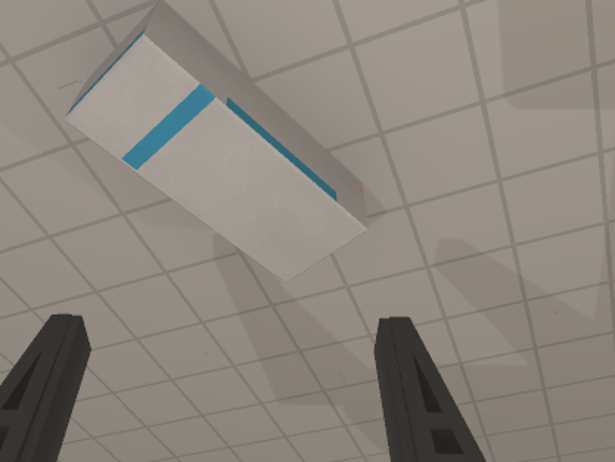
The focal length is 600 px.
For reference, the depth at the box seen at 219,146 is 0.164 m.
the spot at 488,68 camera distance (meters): 0.177
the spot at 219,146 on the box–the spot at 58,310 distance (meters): 0.129
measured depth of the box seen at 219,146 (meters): 0.164
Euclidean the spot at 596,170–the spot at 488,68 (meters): 0.056
